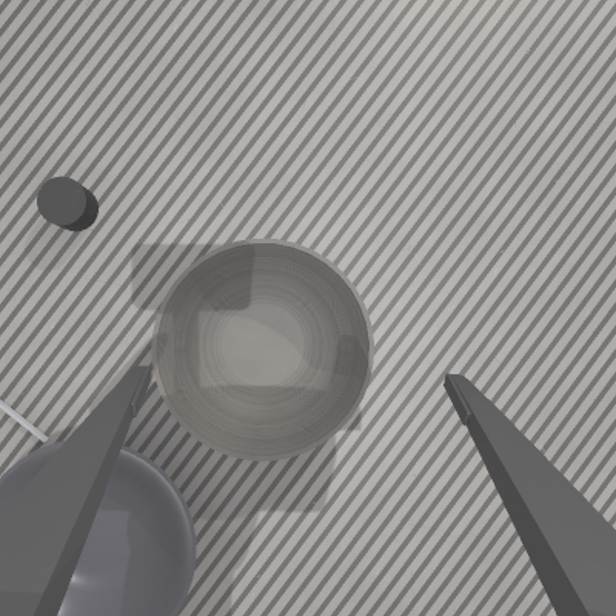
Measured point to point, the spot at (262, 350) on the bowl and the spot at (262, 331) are 0.013 m apart.
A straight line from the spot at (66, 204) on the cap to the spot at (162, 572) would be 0.257 m long.
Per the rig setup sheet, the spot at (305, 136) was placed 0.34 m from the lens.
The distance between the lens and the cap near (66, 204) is 0.299 m.
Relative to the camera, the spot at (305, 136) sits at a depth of 0.34 m.
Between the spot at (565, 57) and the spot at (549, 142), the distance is 0.064 m.
